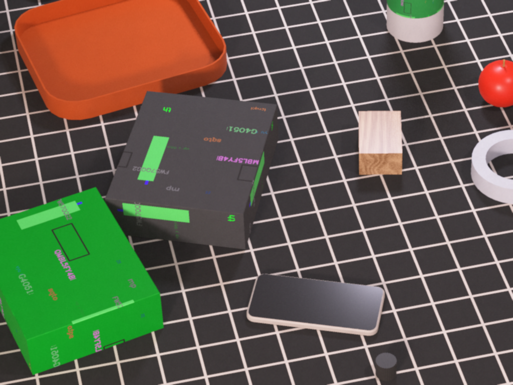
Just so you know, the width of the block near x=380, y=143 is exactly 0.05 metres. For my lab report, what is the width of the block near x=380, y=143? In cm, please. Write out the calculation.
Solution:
Physical span = 5.0 cm, as given
Answer: 5.0 cm
